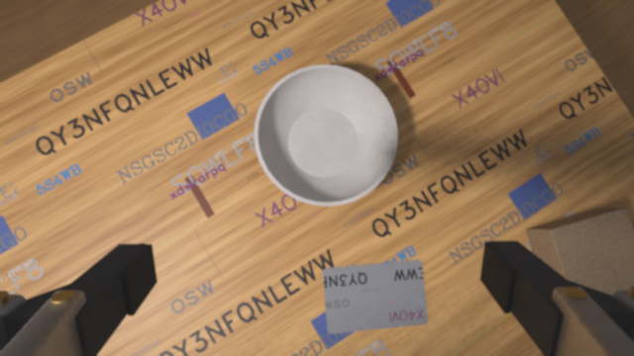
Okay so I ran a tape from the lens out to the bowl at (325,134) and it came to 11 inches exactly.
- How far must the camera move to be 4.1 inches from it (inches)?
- 6.9 inches
